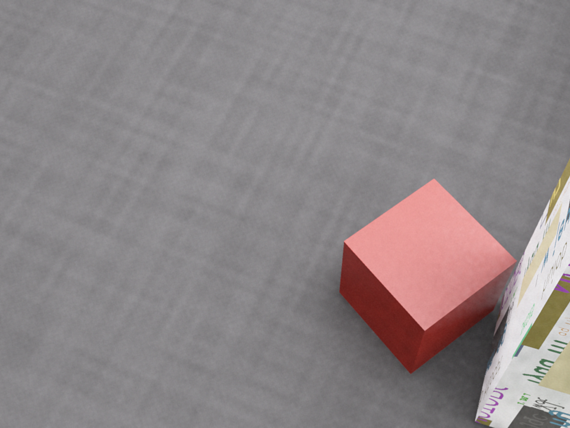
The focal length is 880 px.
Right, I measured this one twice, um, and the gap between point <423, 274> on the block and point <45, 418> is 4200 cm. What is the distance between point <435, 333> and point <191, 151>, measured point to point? Straight line: 12.6 cm.
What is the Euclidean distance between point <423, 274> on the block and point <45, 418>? I think there's been a mix-up: it looks like 13.5 cm, not 4200 cm.
